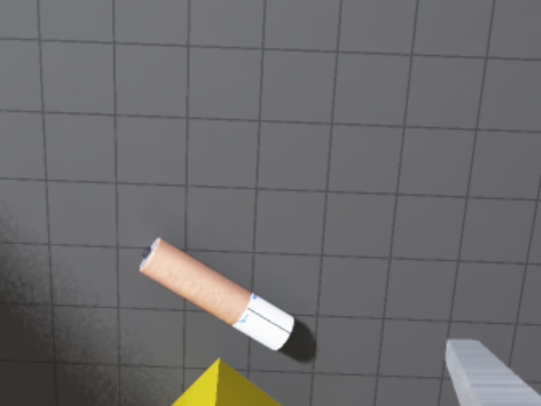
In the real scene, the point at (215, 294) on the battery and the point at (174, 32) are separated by 0.07 metres, point to point.
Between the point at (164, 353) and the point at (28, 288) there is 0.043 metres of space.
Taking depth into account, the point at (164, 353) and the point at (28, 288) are 0.043 metres apart.
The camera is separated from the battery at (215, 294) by 0.21 metres.
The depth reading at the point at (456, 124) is 0.205 metres.
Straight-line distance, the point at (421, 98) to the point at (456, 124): 0.012 metres.
